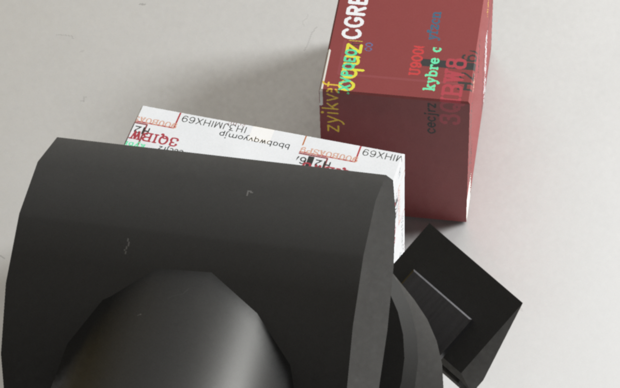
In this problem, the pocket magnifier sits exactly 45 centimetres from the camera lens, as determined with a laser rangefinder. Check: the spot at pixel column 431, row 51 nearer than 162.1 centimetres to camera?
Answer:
yep
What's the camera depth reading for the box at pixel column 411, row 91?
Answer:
101.6 centimetres
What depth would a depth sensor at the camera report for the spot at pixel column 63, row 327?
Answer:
49.2 centimetres
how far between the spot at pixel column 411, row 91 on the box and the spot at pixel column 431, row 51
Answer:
2.7 centimetres
